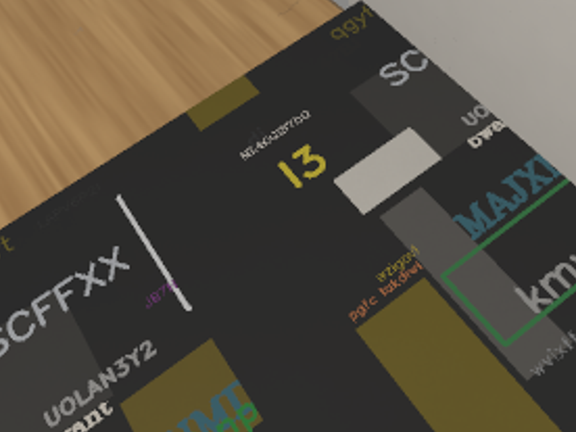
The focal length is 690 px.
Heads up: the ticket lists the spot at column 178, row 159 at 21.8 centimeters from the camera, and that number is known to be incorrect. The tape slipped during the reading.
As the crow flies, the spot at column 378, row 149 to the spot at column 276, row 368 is 5.3 centimeters.
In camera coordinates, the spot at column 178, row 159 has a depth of 16.5 centimeters.
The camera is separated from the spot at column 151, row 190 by 16.2 centimeters.
